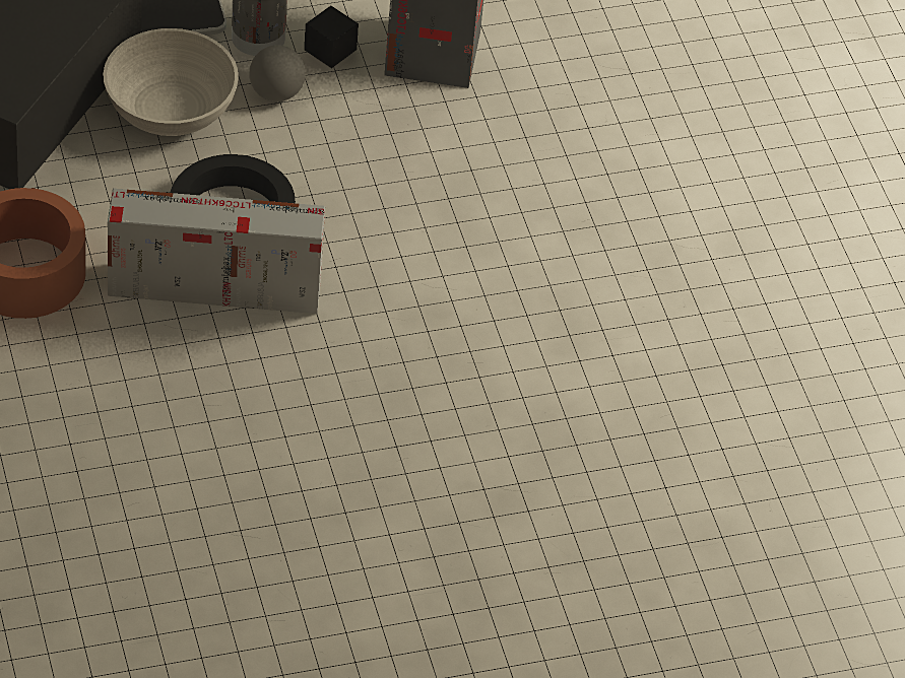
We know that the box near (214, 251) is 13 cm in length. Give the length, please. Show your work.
True size ≈ 13.0 cm (your figure)
There's nothing to calculate: the length is 13.0 cm.
